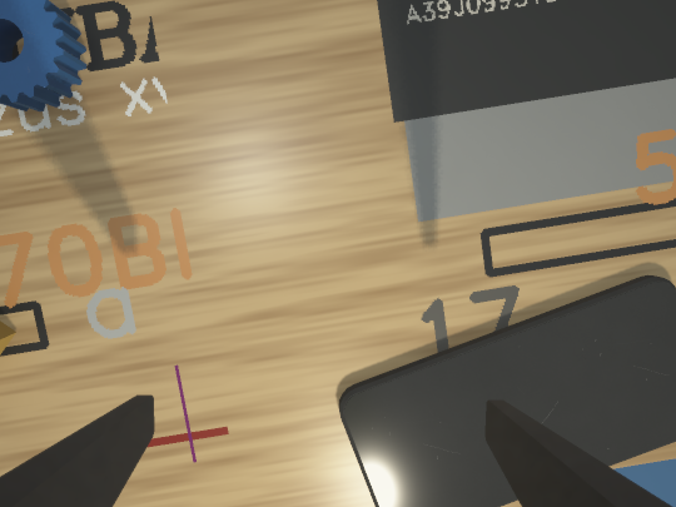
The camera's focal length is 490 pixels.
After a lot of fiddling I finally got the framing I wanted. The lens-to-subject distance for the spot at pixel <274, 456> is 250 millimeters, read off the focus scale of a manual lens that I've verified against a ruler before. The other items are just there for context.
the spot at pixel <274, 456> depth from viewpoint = 250 millimeters
